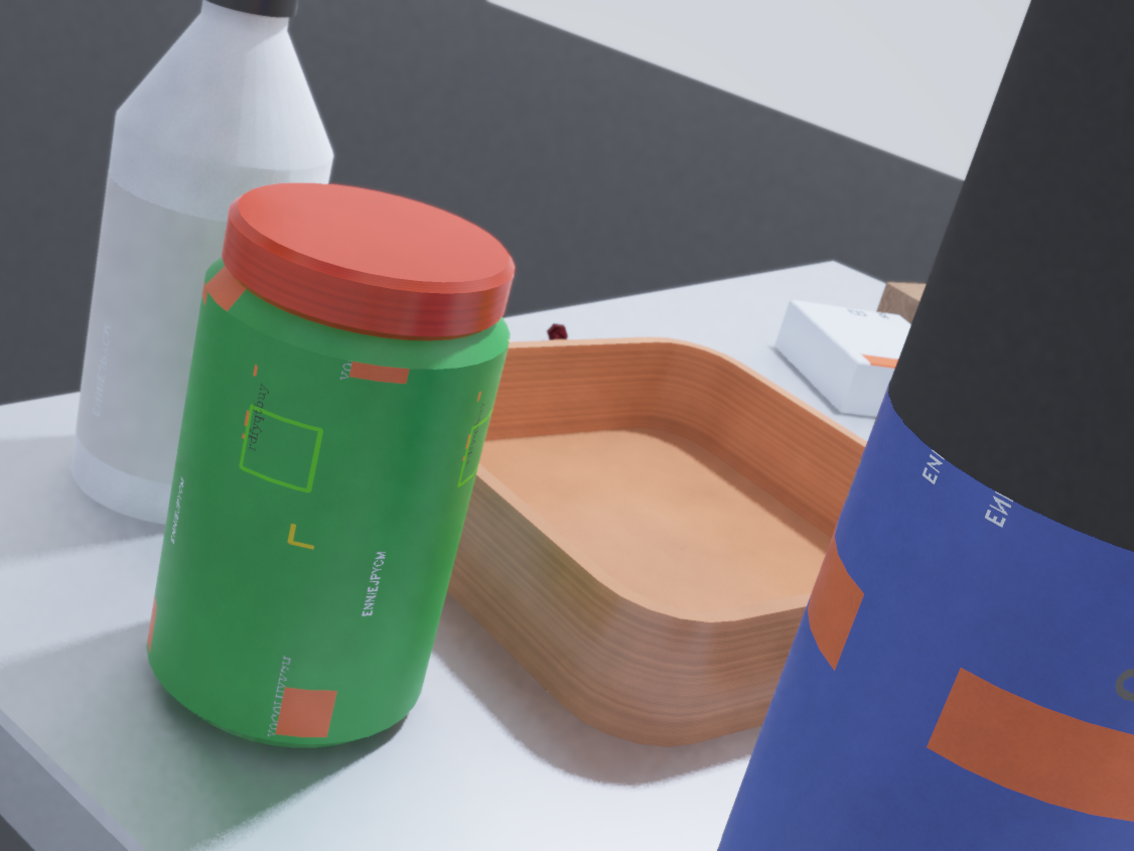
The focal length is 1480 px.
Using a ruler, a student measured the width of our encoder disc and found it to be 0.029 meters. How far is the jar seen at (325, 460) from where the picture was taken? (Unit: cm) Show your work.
Physical span ~ 7.5 cm
Endpoints: (179, 444), (471, 491)
Span in the image = sqrt((471 - 179)**2 + (491 - 444)**2) = 296 px
Distance = focal length * physical span / span in the image = 1480 * 7.5 / 296 = 37.5 cm
